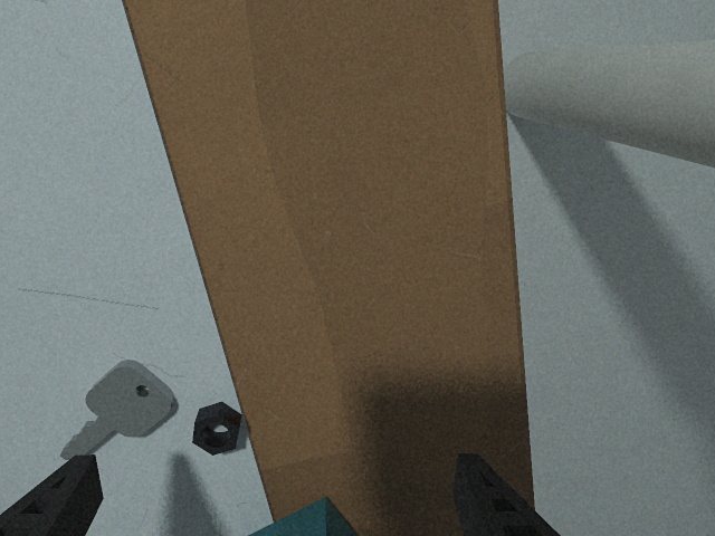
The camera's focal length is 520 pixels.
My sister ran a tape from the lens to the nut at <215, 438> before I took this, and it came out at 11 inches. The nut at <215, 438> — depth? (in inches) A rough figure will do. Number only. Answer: 11
